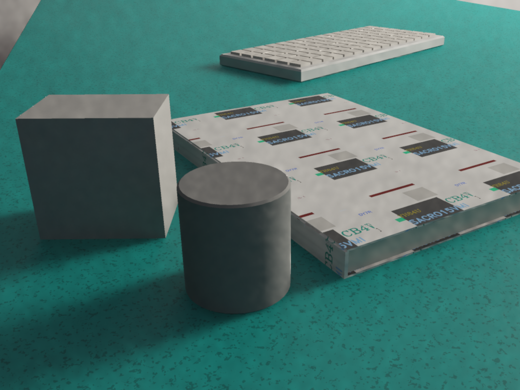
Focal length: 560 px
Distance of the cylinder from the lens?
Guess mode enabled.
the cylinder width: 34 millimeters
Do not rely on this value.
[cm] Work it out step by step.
True span ~ 4.4 cm
Endpoints: (181, 237), (290, 237)
Span in the image = 290 - 181 = 109 px
Distance from the camera = focal length * true span / span in the image = 560 * 4.4 / 109 = 22.6 cm
